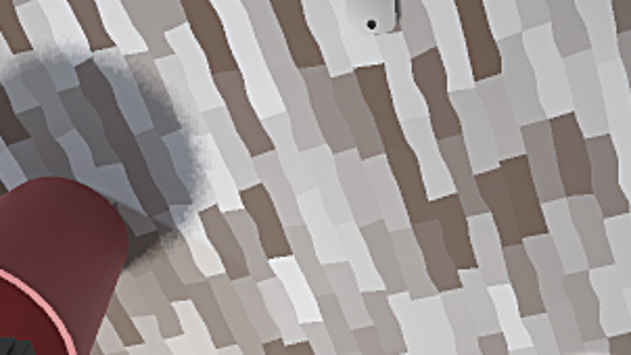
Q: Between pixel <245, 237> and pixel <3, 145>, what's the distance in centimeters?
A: It's about 12.1cm.
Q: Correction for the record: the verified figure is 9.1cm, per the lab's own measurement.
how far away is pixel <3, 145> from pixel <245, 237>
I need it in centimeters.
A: According to the information above, 9.1cm.
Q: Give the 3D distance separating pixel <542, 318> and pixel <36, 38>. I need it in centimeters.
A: It comes to 20.1cm.
